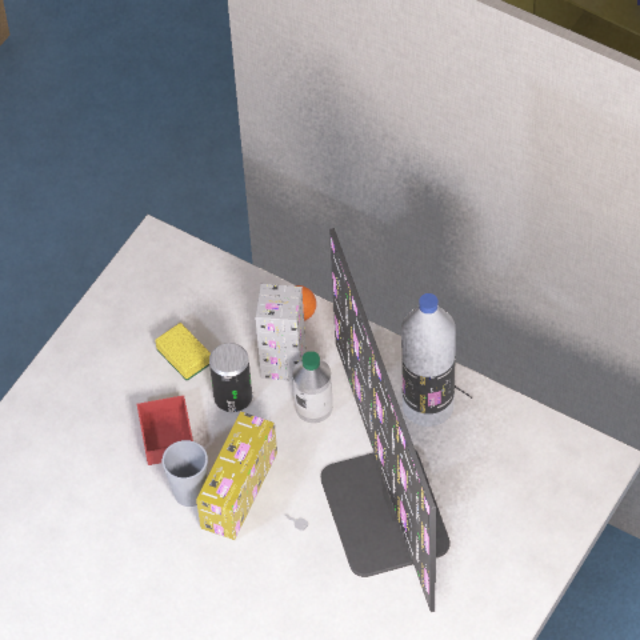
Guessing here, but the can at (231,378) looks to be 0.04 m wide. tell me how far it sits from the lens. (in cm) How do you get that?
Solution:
True span ≈ 6.2 cm
Endpoints: (212, 379), (249, 375)
Span in the image = √((249 − 212)² + (379 − 375)²) = 37 px
Focal length ≈ 2630 px
Distance = focal length × true span / span in the image = 2630 × 6.2 / 37 = 440.7 cm
